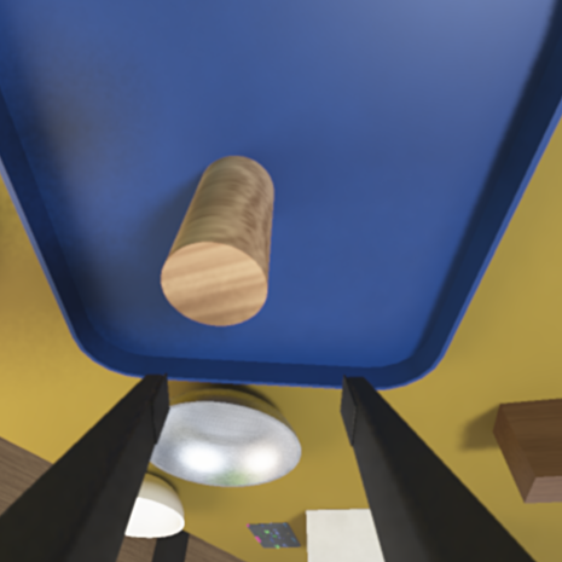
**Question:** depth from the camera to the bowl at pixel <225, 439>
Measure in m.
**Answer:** 0.335 m.

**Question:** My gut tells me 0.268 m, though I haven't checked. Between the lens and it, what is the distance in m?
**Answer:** 0.335 m.

